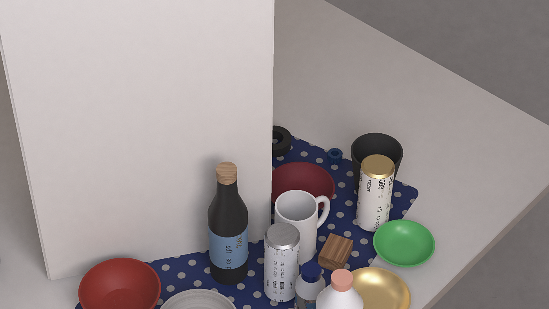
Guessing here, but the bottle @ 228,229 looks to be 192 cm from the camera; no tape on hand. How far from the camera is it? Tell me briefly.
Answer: Roughly 167 cm.
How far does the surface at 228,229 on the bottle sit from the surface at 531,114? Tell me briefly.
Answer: Around 189 cm, point to point.
